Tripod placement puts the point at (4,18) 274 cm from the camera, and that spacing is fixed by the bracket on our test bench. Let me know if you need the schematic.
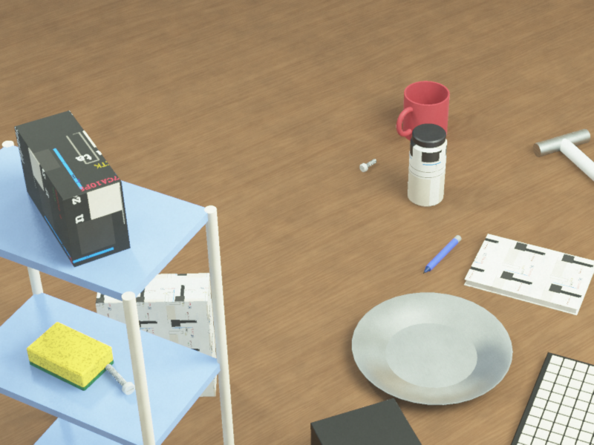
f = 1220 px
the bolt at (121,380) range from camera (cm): 149
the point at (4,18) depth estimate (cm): 274
